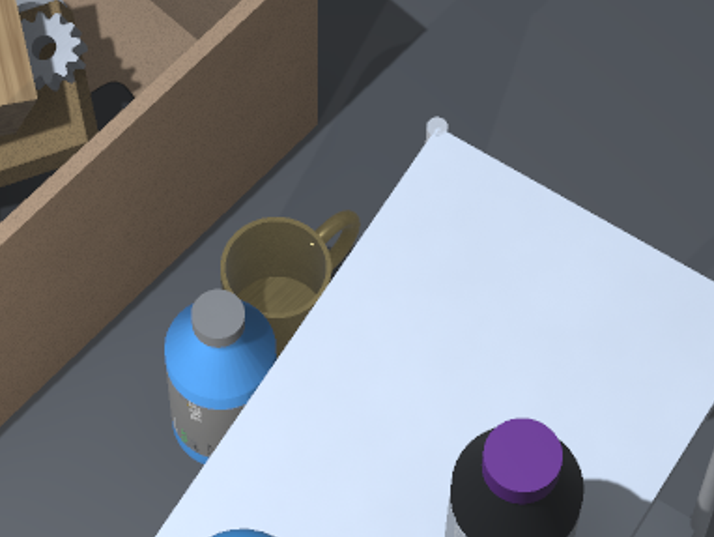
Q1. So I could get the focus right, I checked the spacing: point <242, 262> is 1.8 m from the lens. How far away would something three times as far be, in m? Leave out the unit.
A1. 5.4

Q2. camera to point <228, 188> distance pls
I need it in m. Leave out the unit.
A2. 1.83

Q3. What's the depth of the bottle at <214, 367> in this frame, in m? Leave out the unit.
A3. 1.69

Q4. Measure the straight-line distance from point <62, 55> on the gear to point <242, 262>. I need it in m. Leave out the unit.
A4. 0.16

